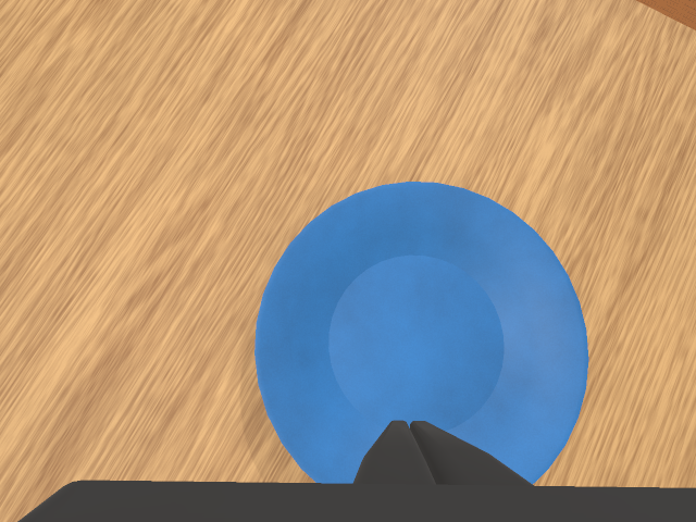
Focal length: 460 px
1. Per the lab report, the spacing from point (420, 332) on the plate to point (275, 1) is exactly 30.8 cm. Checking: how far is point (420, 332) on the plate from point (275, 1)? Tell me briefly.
30.8 cm
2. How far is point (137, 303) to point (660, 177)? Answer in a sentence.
It comes to 44 cm.
